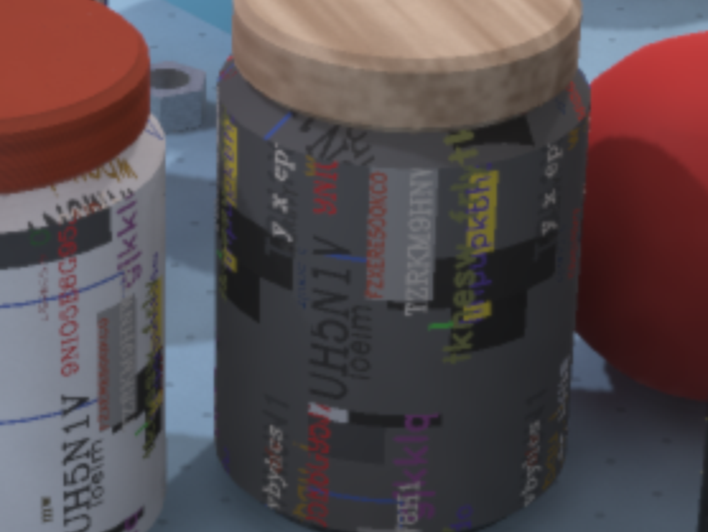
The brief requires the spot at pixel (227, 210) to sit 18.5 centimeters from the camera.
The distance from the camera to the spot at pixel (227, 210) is 61.3 centimeters.
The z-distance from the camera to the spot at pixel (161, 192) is 59.6 centimeters.
